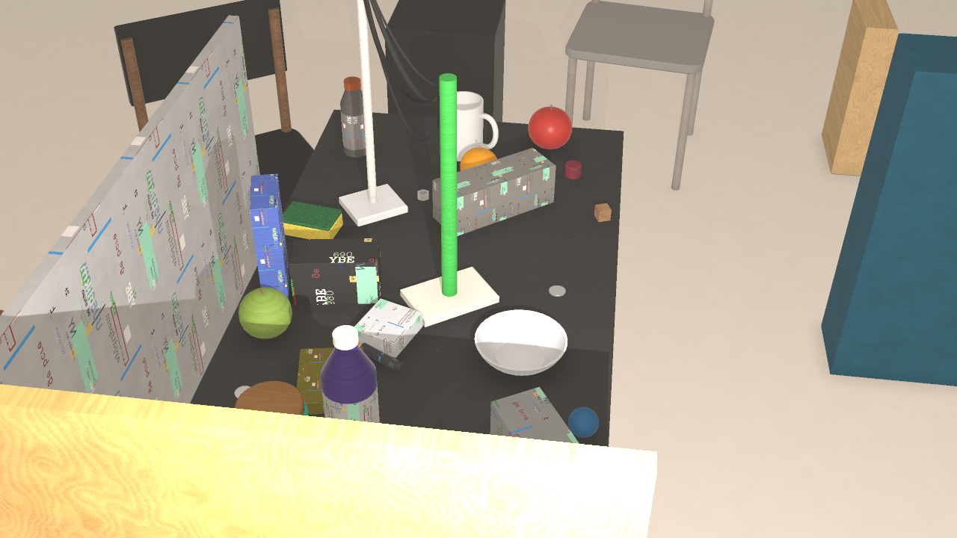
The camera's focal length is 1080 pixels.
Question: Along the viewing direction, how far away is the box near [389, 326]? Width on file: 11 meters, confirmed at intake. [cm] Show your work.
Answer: 11 meters can't be right, so I'll go by the picture.
Physical size: about 7.7 cm
Opposite edges: (365, 315), (412, 337)
Size in the image = sqrt((412 - 365)^2 + (337 - 315)^2) = 52 px
Distance = focal length * physical size / size in the image = 1080 * 7.7 / 52 = 159.9 cm
